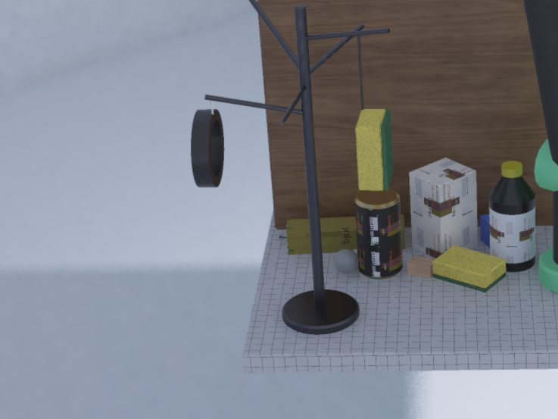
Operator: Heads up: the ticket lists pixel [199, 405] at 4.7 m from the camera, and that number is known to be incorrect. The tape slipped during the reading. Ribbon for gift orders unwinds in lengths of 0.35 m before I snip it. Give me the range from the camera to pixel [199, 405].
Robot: 3.92 m.
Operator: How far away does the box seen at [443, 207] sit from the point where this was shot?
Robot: 2.45 m.
